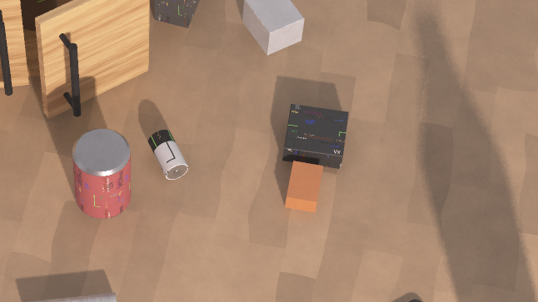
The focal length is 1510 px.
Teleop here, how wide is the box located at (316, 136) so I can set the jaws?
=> 0.08 m
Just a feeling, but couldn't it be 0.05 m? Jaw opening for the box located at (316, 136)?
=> 0.08 m
